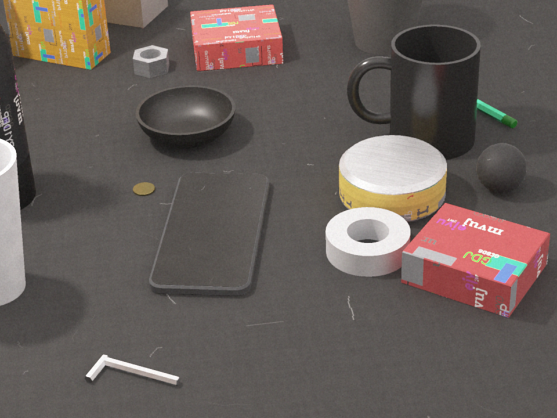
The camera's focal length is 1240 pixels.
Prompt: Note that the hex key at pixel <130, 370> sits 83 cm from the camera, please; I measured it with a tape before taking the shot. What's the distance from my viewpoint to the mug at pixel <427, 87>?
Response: approx. 100.5 cm

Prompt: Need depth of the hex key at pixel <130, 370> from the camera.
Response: 83 cm

